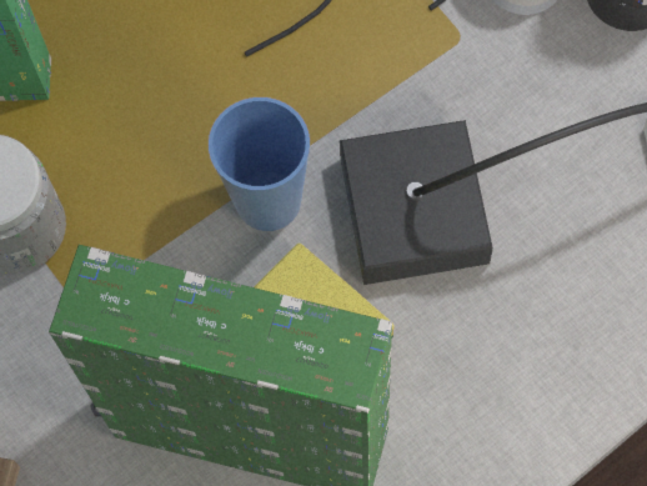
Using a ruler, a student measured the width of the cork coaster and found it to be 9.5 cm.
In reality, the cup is 7.4 cm wide.
